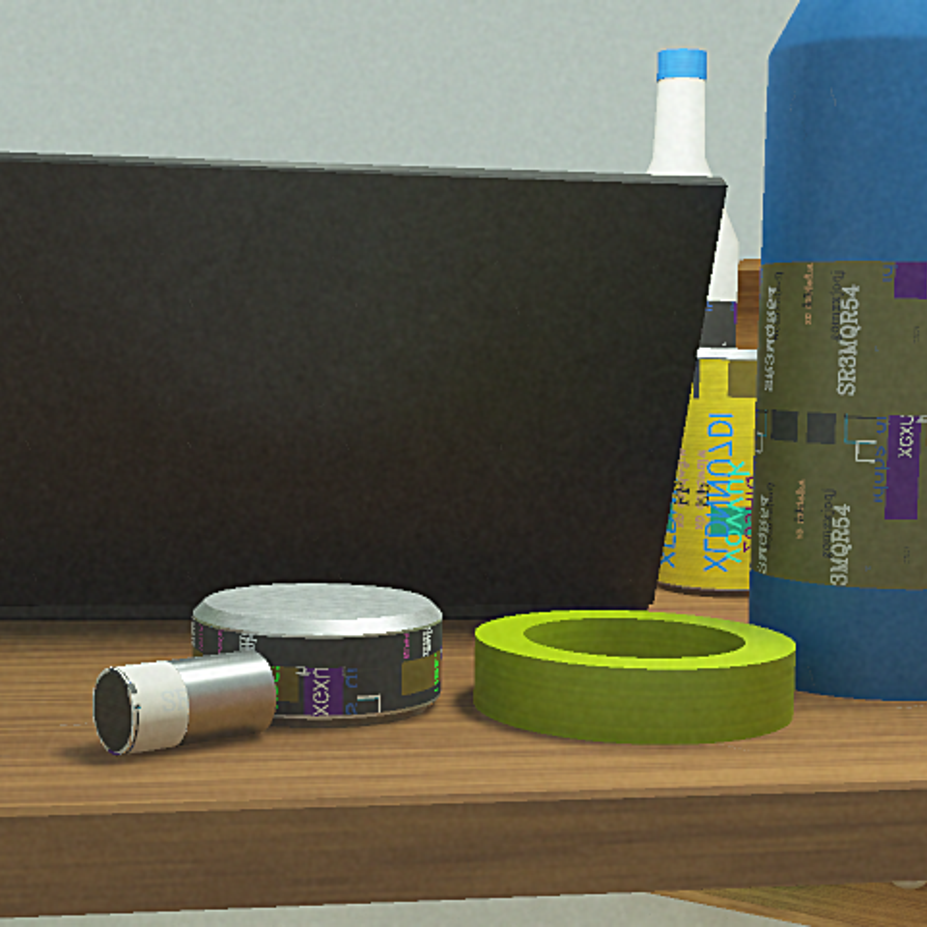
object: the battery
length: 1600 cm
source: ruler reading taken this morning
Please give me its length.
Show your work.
1600 cm can't be right, so I'll go by the picture.
Depth ≈ 50.1 cm
Edge pixels: (93, 714), (275, 691)
Apparent span = sqrt((275 - 93)^2 + (714 - 691)^2) = 183 px
Focal length ≈ 1650 px
Physical span = depth * apparent span / focal length = 50.1 * 183 / 1650 = 5.6 cm
